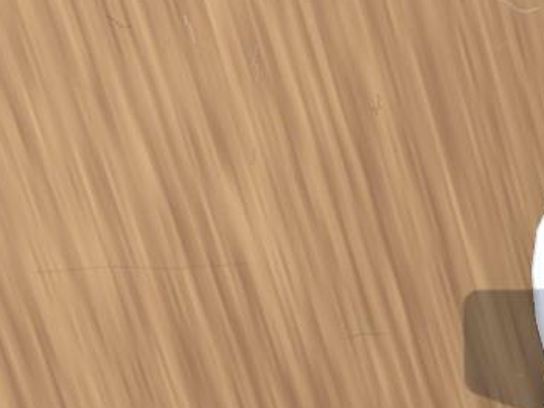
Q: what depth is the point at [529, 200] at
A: 167 millimetres
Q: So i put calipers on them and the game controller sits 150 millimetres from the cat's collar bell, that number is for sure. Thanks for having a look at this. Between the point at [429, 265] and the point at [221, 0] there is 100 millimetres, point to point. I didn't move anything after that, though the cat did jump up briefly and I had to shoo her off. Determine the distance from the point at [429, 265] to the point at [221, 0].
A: 100 millimetres
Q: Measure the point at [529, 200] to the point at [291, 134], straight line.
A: 73 millimetres
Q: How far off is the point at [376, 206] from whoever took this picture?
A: 176 millimetres
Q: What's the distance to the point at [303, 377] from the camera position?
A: 178 millimetres
